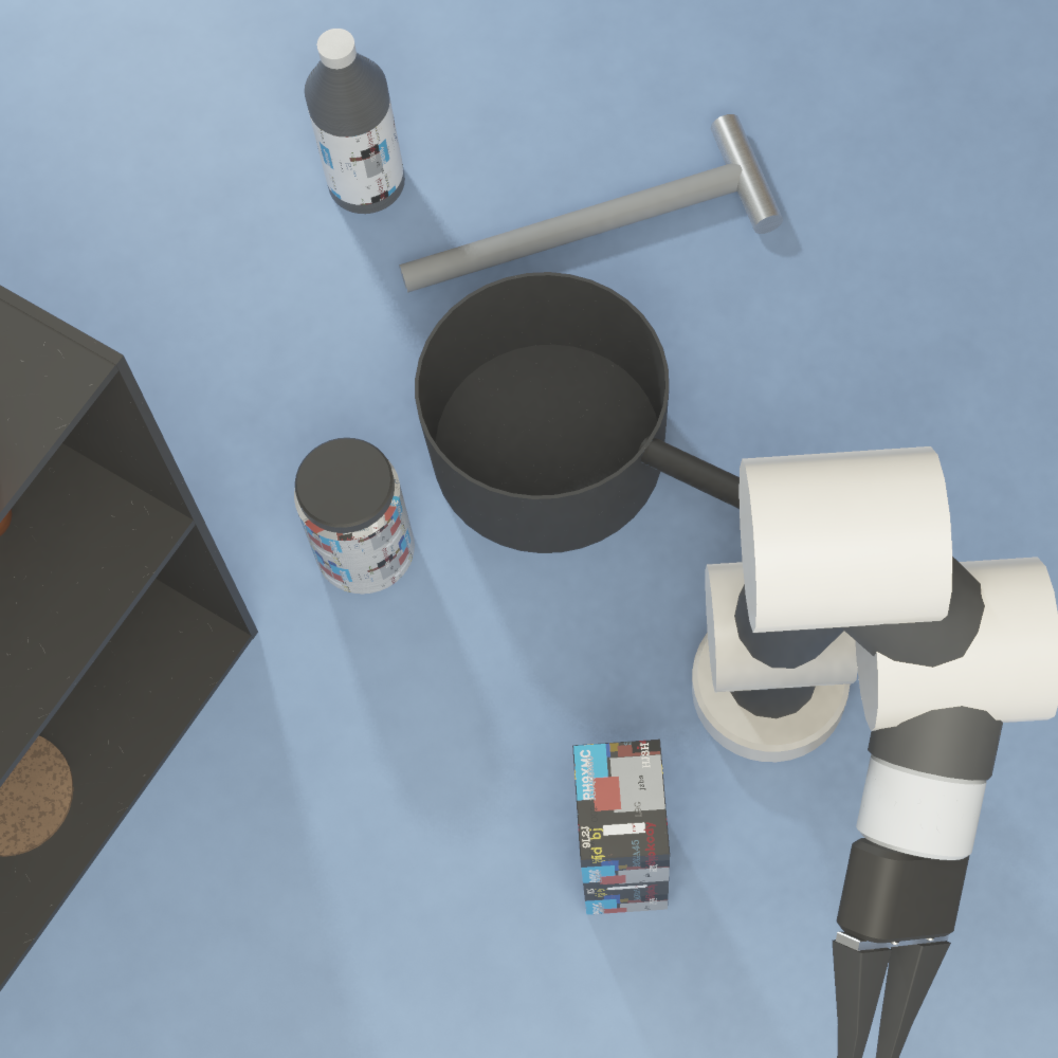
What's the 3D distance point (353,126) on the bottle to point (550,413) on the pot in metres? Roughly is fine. About 0.3 m.
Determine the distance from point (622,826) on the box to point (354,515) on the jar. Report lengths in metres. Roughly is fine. About 0.3 m.
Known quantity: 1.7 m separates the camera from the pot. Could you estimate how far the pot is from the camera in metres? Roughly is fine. 1.7 m.
